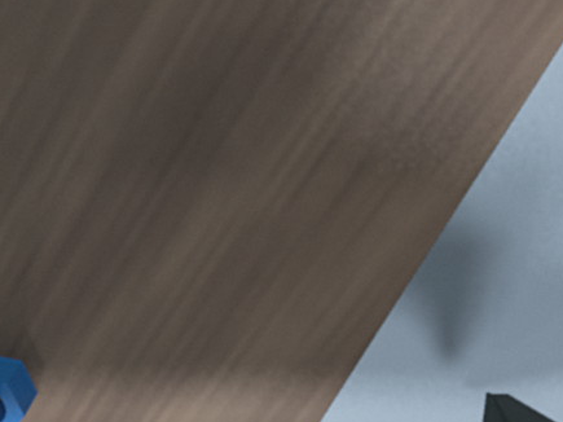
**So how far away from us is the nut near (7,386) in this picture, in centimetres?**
Its depth is about 13.5 centimetres.

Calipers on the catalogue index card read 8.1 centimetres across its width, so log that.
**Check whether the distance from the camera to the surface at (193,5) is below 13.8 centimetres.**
Yes

